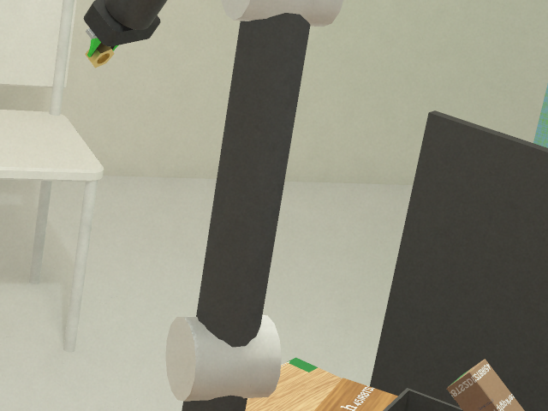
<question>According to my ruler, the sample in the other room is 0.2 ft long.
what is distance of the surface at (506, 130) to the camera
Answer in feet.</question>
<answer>Around 16.4 ft</answer>
